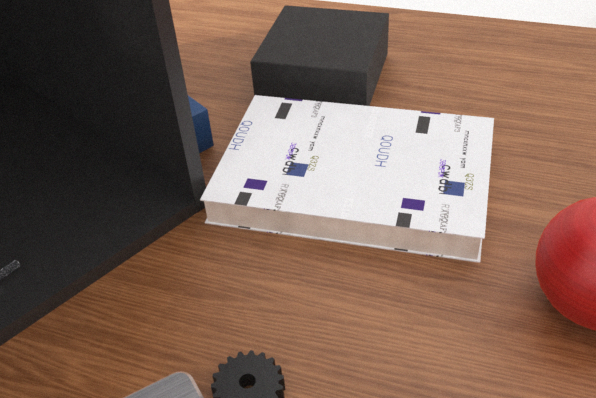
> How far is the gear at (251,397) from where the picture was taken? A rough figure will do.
38 cm
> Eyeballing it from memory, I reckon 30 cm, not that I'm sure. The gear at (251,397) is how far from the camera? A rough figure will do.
38 cm
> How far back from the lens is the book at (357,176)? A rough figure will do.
49 cm
